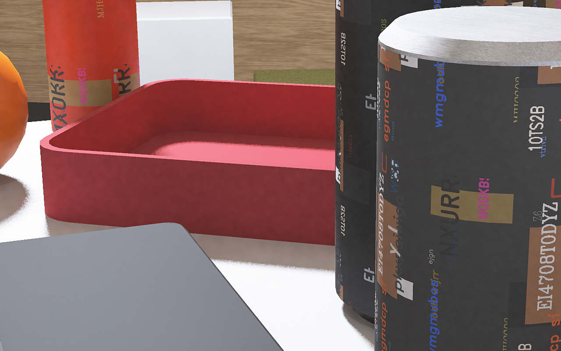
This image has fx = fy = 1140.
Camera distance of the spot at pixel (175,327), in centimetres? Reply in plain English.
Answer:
I'd say 38.1 cm.
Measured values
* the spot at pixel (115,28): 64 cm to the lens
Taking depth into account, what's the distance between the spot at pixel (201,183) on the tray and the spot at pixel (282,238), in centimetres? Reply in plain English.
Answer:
It comes to 4.3 cm.
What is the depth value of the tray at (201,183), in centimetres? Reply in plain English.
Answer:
49.9 cm from the camera.
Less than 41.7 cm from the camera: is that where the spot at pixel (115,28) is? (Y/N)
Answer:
N.
